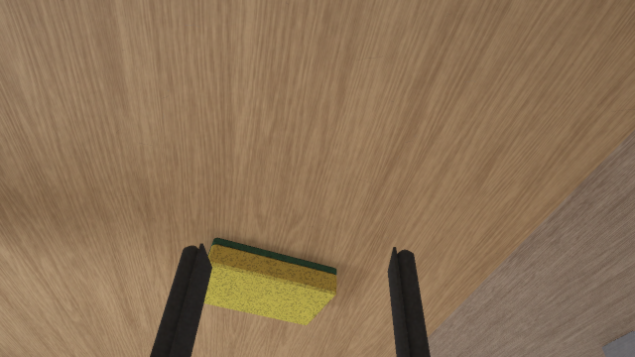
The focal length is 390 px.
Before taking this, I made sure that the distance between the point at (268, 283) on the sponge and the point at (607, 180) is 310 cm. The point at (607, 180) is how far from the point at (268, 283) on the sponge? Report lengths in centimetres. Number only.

310

